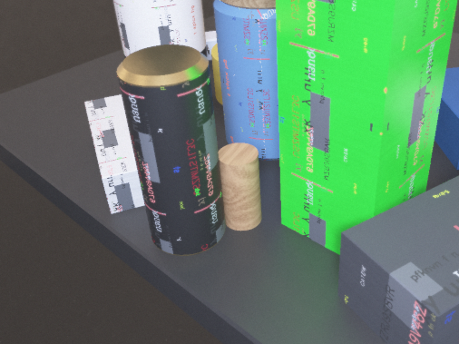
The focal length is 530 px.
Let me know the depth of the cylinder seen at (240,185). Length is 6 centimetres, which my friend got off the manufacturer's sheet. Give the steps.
True span ≈ 6.0 cm (from the question)
Opposite edges: (237, 142), (243, 229)
Apparent span = √((243 − 237)² + (229 − 142)²) = 87 px
Distance = focal length × true span ÷ apparent span = 530 × 6.0 ÷ 87 = 36.6 cm
